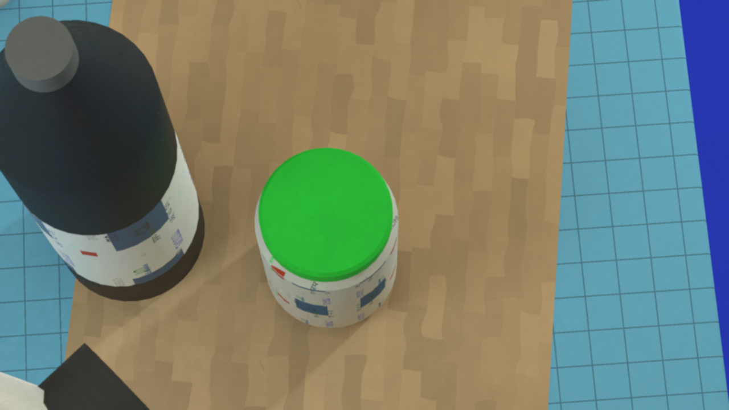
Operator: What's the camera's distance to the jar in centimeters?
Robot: 96.4cm.
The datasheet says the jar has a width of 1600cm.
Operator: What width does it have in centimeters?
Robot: I think there's been a mix-up: it looks like 7.6cm, not 1600cm.
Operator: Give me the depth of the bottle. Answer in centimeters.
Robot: 84.7cm.
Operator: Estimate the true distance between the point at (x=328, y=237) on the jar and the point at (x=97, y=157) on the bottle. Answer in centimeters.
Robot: 16.2cm.
